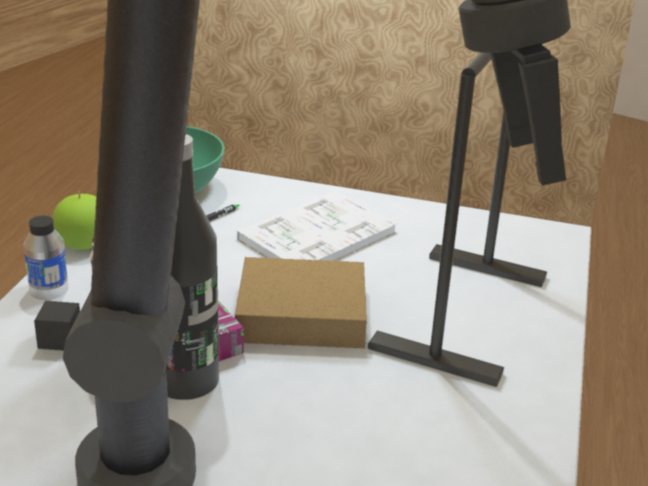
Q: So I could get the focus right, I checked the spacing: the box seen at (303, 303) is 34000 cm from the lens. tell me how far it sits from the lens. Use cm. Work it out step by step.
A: 34000 cm can't be right, so I'll go by the picture.
True span ≈ 15.7 cm
Edges: (237, 299), (365, 305)
Span in pixels = √((365 - 237)² + (305 - 299)²) = 128 px
Focal length ≈ 950 px
Distance from the camera = focal length · true span / span in pixels = 950 · 15.7 / 128 = 116.5 cm
